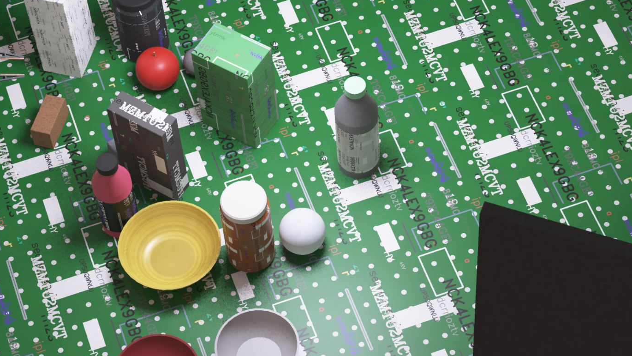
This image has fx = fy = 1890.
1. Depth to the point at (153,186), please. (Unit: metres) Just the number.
2.75
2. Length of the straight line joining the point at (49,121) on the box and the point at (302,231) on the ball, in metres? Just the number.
0.43
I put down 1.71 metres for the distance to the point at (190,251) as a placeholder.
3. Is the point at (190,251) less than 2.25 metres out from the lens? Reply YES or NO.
NO
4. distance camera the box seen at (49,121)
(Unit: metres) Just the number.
2.8
